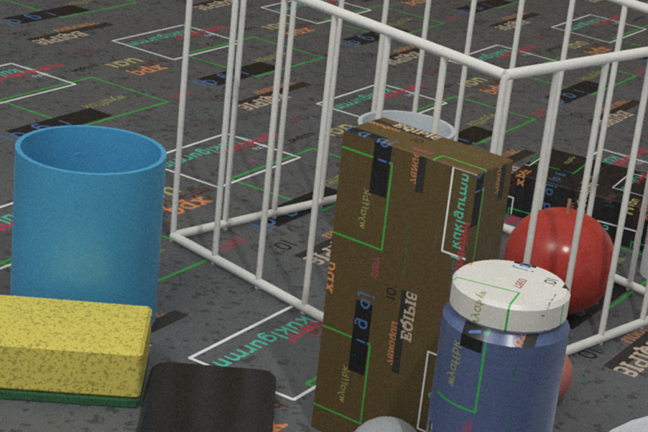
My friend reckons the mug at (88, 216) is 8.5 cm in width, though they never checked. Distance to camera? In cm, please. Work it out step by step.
Real size ≈ 8.8 cm
Endpoints: (13, 218), (161, 228)
Apparent size = √((161 − 13)² + (228 − 218)²) = 148 px
Focal length ≈ 1580 px
Depth = focal length × real size / apparent size = 1580 × 8.8 / 148 = 93.9 cm
